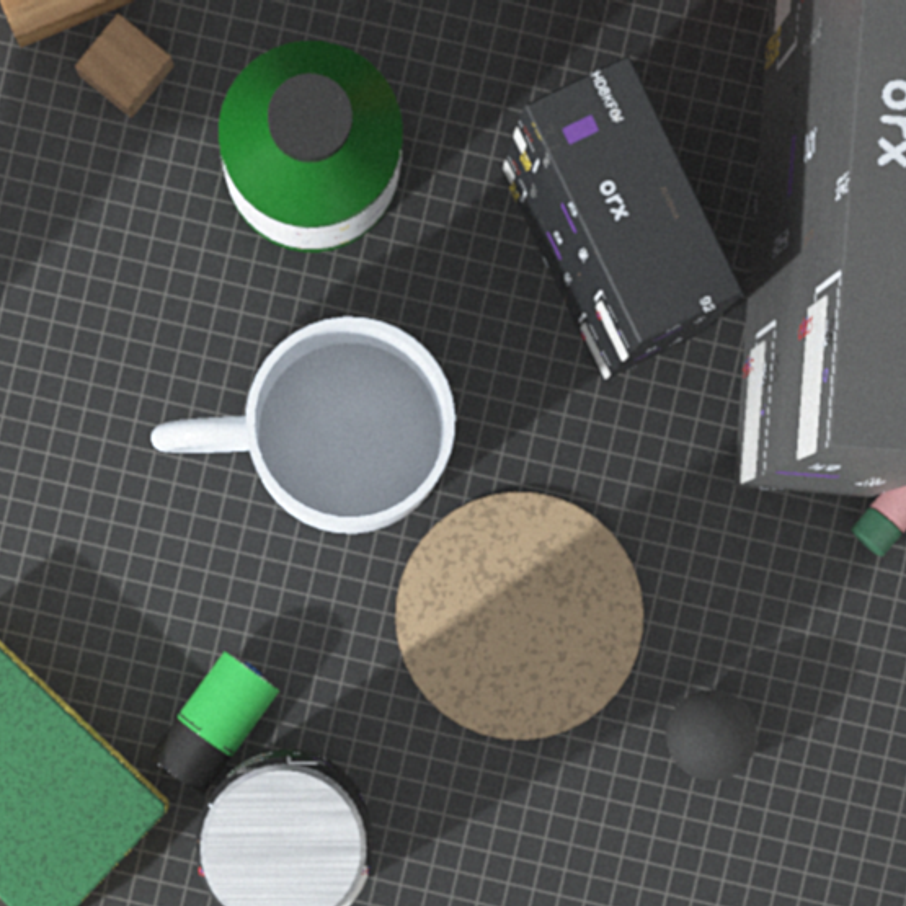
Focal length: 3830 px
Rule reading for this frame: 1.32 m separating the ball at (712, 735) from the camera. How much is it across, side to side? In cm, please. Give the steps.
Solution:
Distance from the camera ≈ 132.0 cm (from the question)
Edge pixels: (666, 735), (756, 735)
Apparent span = 756 − 666 = 90 px
Actual span = distance from the camera × apparent span ÷ focal length = 132.0 × 90 ÷ 3830 = 3.1 cm
